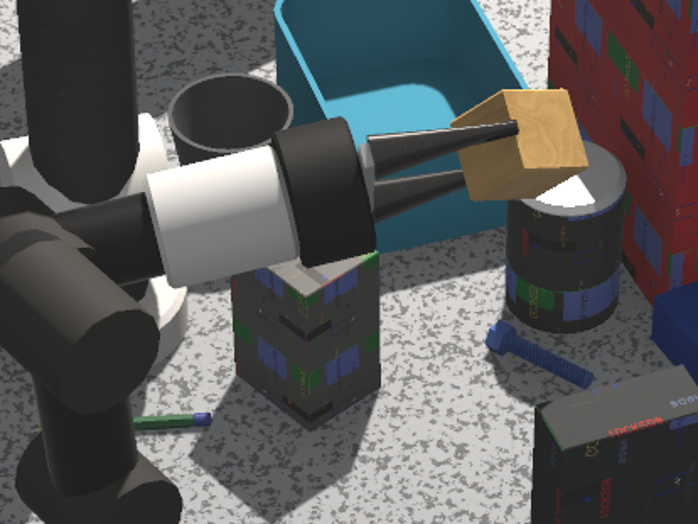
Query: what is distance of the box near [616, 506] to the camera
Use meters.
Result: Close to 1.6 m.
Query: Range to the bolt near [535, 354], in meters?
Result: I'd say 1.84 m.
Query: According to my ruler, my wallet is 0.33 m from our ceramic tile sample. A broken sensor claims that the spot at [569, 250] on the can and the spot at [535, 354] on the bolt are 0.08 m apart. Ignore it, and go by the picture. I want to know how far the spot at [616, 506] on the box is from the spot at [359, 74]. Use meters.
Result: That's roughly 0.55 m.
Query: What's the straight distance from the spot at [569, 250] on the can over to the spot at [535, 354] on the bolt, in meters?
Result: Approximately 0.07 m.
